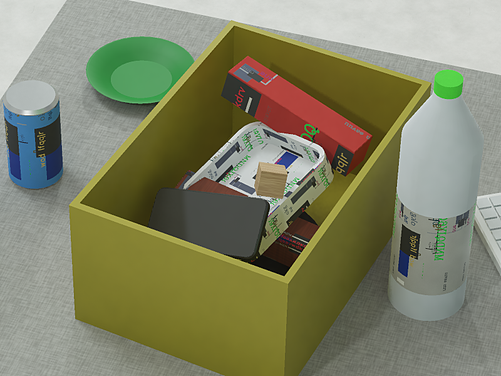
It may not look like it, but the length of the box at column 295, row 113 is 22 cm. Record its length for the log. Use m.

0.22 m

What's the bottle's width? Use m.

0.1 m

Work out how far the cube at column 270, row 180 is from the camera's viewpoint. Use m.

2.61 m

